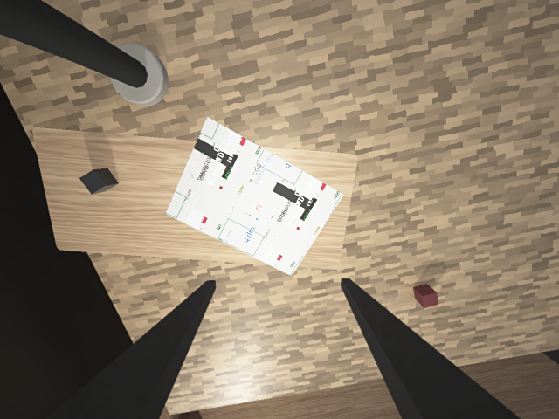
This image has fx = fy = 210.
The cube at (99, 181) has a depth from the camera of 38.2 centimeters.
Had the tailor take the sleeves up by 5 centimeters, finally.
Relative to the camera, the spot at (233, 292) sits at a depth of 48.3 centimeters.
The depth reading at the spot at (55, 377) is 46.4 centimeters.
